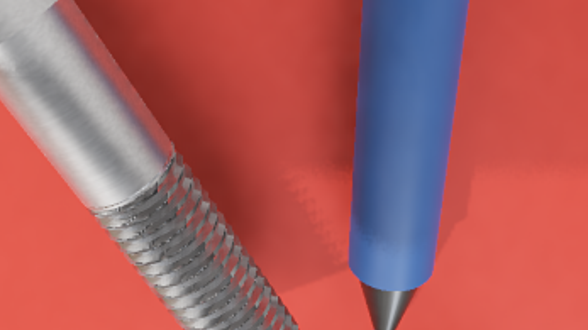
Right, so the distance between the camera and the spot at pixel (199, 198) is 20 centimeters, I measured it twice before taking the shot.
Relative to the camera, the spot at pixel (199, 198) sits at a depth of 20 centimeters.
